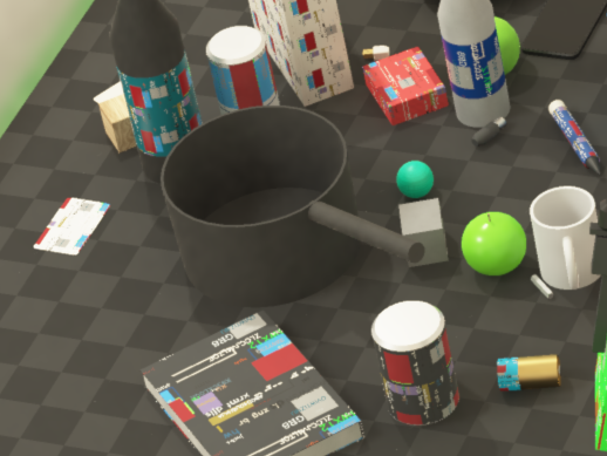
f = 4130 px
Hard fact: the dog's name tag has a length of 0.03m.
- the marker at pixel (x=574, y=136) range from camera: 4.47m
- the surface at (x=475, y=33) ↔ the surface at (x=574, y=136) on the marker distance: 0.16m
